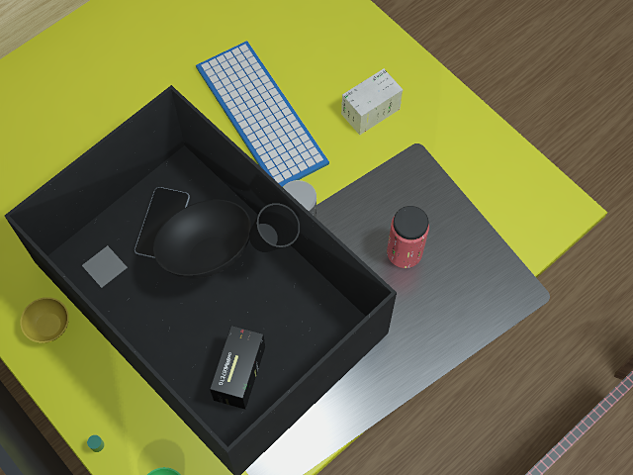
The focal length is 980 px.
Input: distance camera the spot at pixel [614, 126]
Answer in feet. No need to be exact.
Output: It's roughly 10 ft from the lens.
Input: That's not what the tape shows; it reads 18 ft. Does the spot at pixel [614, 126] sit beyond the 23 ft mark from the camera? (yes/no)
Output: no
